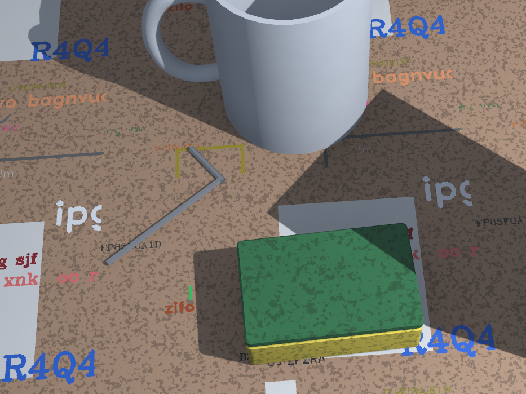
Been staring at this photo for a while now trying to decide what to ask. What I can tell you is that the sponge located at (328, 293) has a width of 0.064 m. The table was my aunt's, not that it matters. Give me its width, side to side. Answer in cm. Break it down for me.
True size = 6.4 cm (given)
No estimate is needed, so the answer is 6.4 cm.
